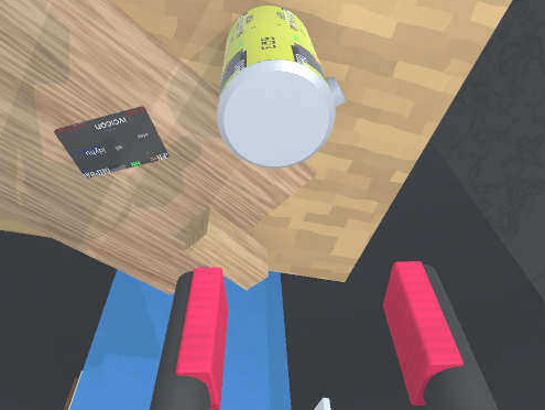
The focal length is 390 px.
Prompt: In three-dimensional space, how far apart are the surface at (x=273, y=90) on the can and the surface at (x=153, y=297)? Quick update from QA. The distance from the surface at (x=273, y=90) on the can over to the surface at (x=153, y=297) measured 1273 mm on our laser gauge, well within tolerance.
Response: 1273 mm

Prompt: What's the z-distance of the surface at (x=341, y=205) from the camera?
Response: 352 mm

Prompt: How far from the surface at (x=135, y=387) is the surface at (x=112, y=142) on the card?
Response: 999 mm

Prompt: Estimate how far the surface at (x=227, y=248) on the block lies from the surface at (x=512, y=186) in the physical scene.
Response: 480 mm

